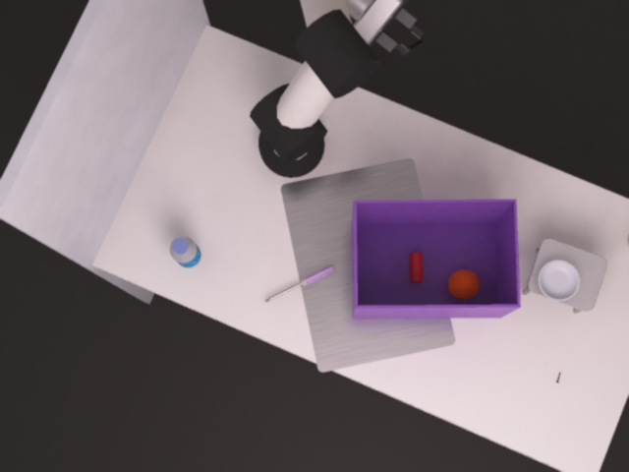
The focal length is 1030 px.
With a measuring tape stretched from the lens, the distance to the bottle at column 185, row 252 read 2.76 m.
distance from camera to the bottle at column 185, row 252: 2.76 m
